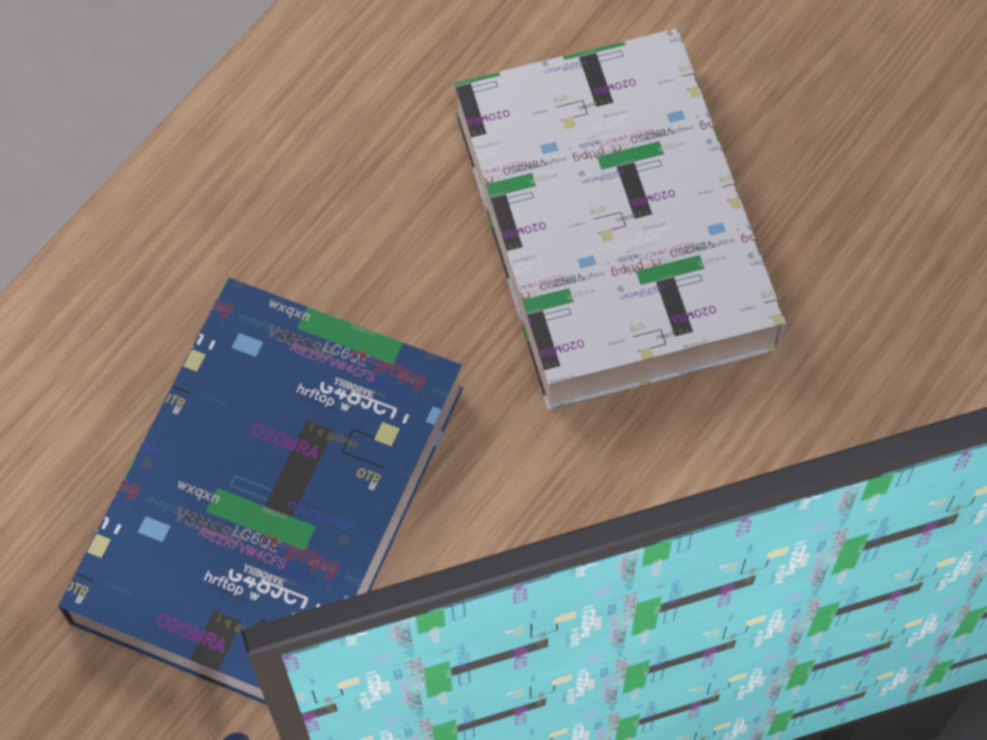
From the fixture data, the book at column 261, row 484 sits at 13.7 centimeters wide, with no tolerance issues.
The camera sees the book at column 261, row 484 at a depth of 111 centimeters.
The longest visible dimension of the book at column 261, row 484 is 19.9 centimeters.
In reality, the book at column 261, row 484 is 13.7 centimeters wide.
